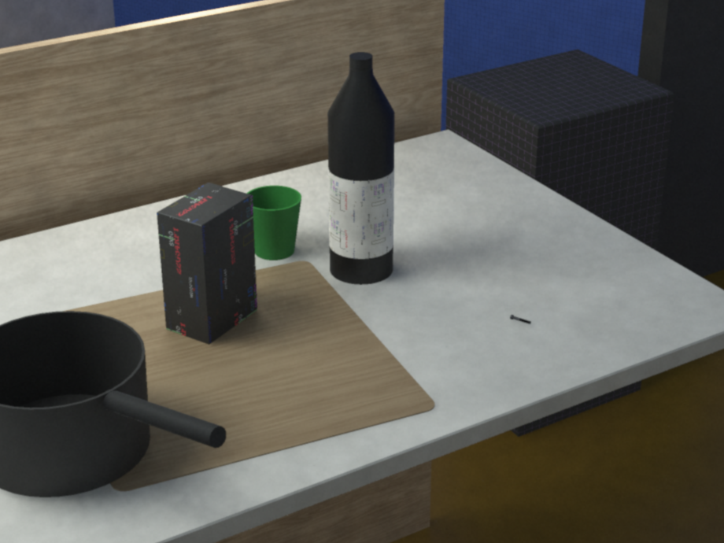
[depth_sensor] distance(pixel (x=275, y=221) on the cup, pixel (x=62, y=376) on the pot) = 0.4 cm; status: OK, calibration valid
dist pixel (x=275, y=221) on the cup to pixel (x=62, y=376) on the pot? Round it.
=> 0.4 cm can't be right. It looks like about 0.4 m.
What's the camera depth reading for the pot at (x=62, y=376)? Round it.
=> 1.6 m
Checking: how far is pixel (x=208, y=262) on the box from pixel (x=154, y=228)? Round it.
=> 0.4 m
